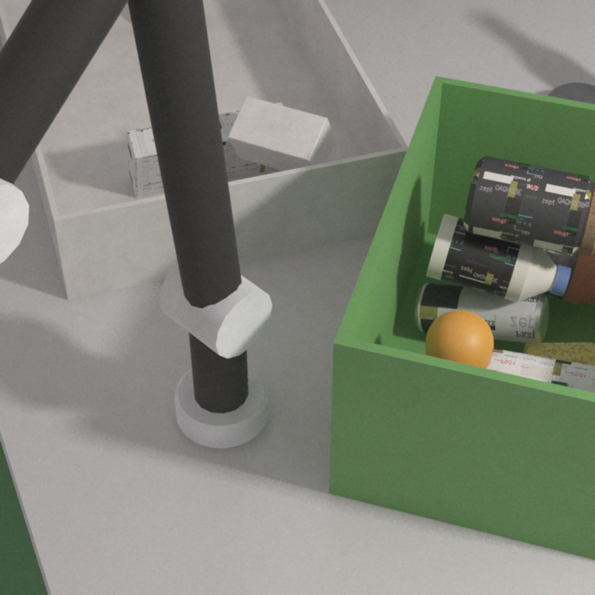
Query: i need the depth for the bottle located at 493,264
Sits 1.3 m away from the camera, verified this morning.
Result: 1.3 m.
